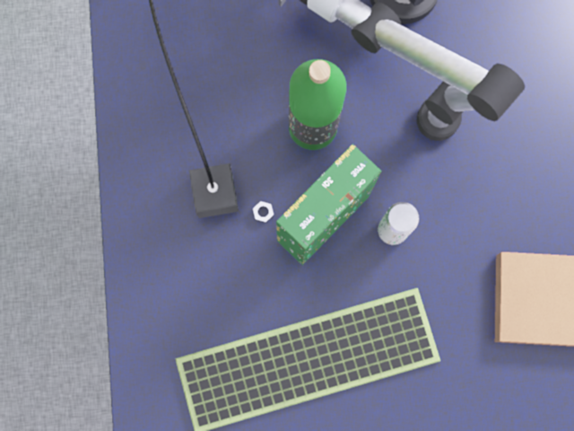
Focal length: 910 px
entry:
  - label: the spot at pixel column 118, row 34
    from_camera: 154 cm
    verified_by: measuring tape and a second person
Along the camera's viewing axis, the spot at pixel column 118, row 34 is 154 cm out.
